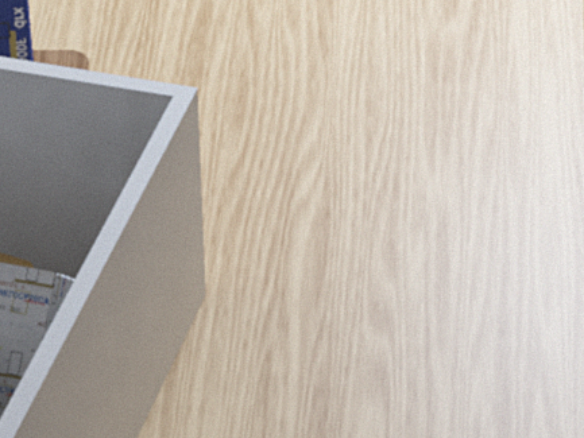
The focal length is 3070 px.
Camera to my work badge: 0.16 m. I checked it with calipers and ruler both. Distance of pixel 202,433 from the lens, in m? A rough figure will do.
1.9
